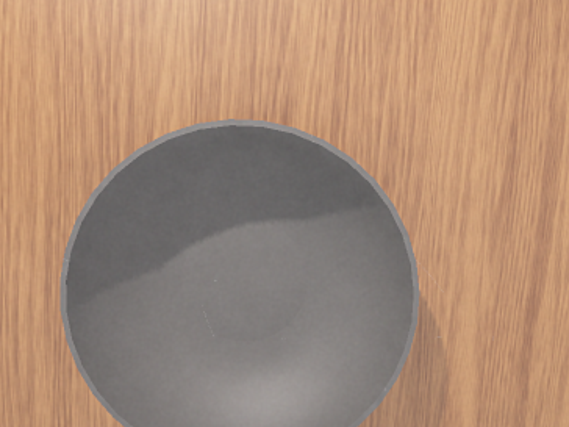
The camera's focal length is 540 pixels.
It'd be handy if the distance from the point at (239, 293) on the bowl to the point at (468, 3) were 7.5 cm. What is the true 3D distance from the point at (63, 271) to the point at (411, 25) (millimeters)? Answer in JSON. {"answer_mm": 232}
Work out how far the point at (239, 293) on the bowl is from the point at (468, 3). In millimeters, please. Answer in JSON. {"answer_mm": 211}
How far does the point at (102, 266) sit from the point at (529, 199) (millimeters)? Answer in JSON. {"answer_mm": 249}
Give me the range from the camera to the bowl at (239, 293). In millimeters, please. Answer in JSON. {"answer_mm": 320}
